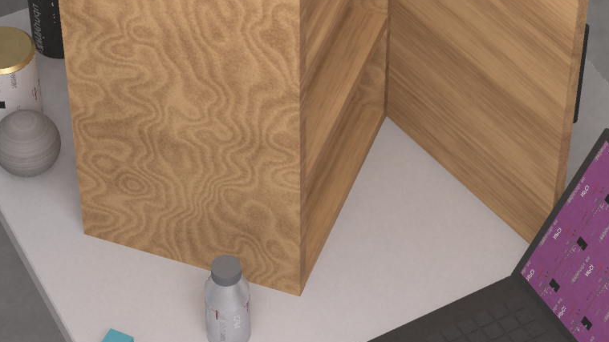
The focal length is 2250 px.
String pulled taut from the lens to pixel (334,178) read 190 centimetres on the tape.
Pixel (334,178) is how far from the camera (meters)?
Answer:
1.9 meters
